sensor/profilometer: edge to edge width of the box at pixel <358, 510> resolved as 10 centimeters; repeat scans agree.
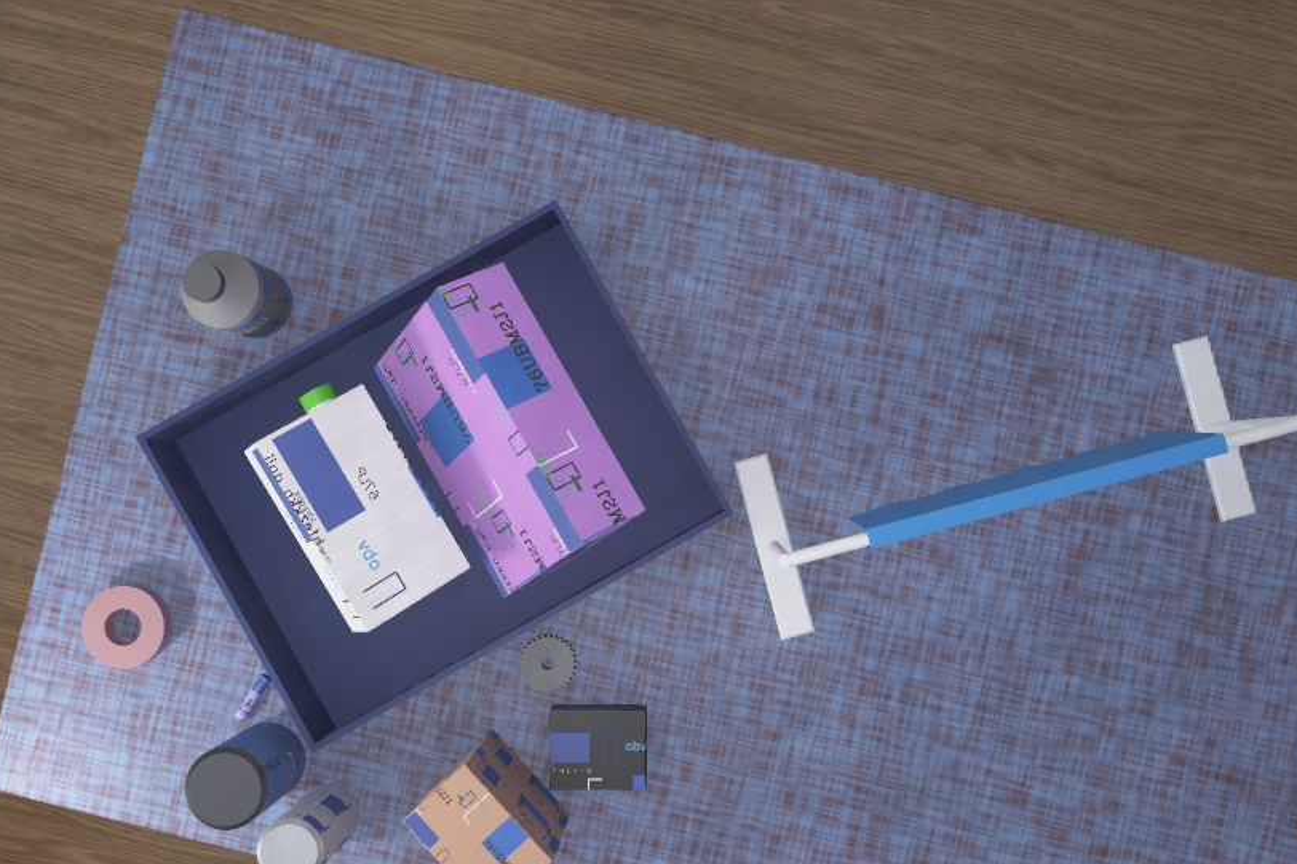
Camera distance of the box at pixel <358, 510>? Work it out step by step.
Actual size: about 10.0 cm (as stated)
Endpoints: (301, 543), (416, 474)
Apparent size = sqrt((416 - 301)^2 + (543 - 474)^2) = 134 px
Focal length: about 1490 px
Depth = focal length * actual size / apparent size = 1490 * 10.0 / 134 = 111.2 cm
